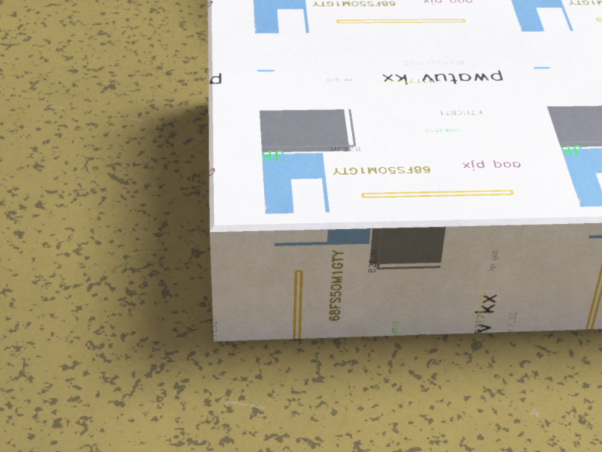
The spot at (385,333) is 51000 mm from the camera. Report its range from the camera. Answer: About 231 mm, going by the photo. Is 51000 mm a typo?
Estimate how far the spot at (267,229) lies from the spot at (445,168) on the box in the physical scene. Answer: 35 mm
